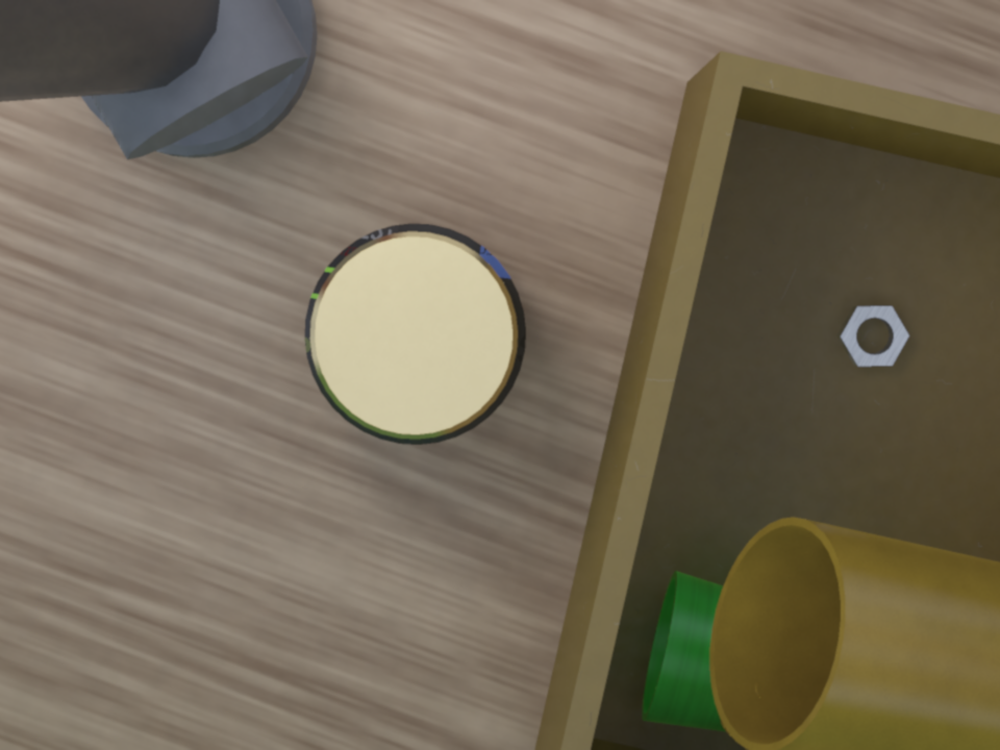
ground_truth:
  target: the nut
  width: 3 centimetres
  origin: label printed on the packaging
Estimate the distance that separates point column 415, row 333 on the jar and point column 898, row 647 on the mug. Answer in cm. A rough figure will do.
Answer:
22 centimetres
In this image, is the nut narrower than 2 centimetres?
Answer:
No
